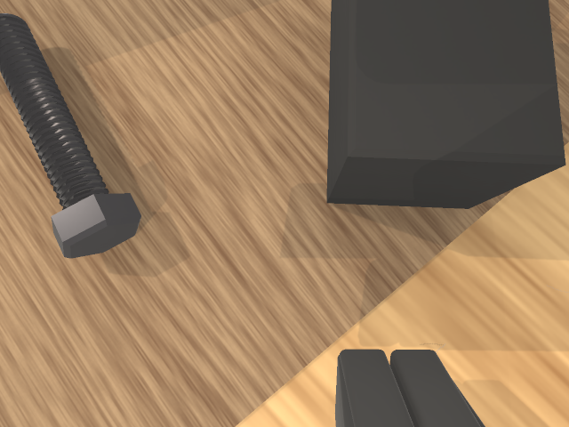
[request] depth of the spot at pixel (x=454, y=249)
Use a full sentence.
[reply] Relative to the camera, the spot at pixel (x=454, y=249) sits at a depth of 10.6 centimeters.
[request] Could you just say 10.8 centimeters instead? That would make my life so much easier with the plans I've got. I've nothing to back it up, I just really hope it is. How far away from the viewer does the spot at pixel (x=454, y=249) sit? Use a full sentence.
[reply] The distance between the lens and the spot at pixel (x=454, y=249) is 10.6 centimeters.
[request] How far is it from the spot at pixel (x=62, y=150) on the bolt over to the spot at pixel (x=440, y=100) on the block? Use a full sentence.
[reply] Measured in 3D, the distance from the spot at pixel (x=62, y=150) on the bolt to the spot at pixel (x=440, y=100) on the block is 8.9 centimeters.
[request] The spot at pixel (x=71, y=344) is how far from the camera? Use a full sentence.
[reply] The distance from the camera to the spot at pixel (x=71, y=344) is 10.1 centimeters.
